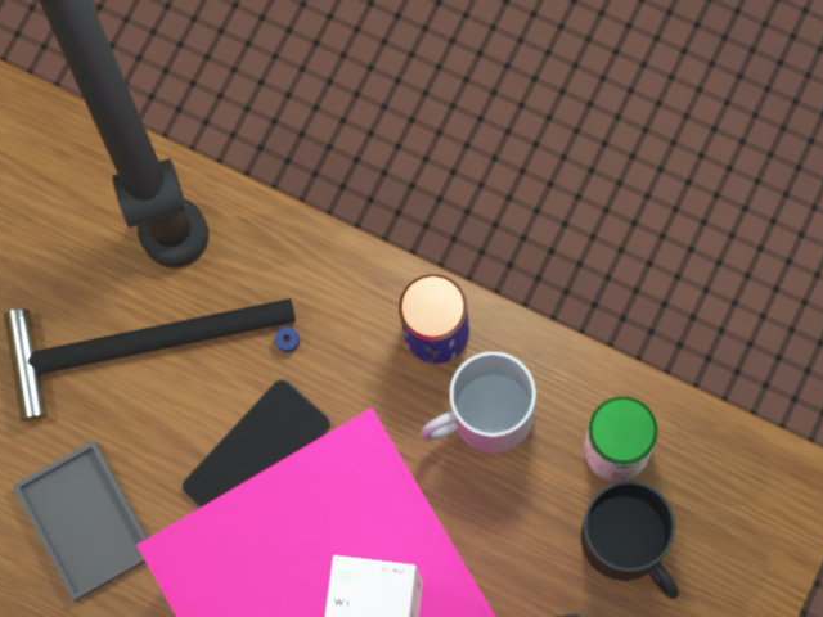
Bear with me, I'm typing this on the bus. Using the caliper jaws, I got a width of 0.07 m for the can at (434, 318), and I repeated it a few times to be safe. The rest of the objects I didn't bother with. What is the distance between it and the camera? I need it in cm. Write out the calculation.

Physical size = 7.0 cm (your figure)
Opposite edges: (401, 321), (467, 315)
Apparent size = sqrt((467 - 401)^2 + (321 - 315)^2) = 66 px
Focal length: about 2120 px
Depth = focal length * physical size / apparent size = 2120 * 7.0 / 66 = 224.8 cm
